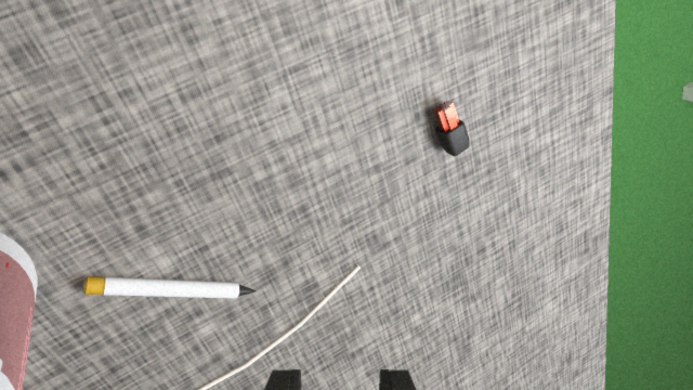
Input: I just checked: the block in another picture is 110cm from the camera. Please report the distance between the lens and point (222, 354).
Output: roughly 32cm
